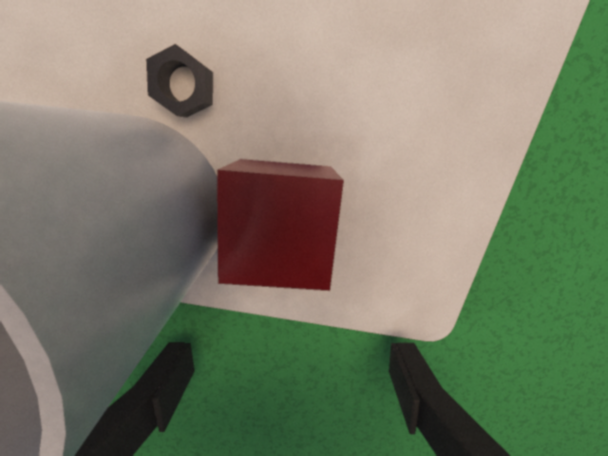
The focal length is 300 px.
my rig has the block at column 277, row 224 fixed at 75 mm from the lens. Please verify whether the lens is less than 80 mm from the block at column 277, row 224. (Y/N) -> Y.
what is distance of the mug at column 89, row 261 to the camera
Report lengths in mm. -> 38 mm.
